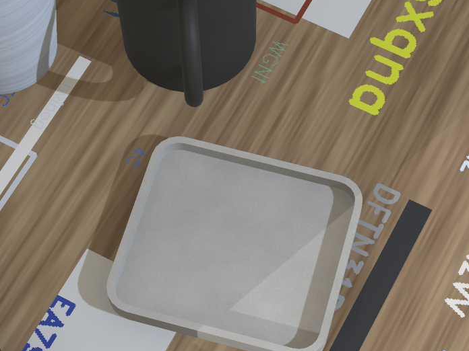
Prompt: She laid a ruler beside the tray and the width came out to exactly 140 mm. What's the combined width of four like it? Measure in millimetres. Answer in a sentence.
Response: It works out to 560 mm.

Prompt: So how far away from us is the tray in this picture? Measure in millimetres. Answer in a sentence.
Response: That's 778 mm.

